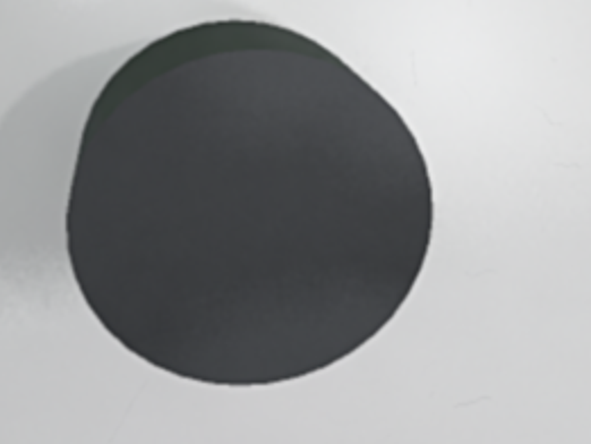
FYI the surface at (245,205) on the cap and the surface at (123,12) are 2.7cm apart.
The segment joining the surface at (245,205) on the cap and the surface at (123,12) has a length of 2.7cm.
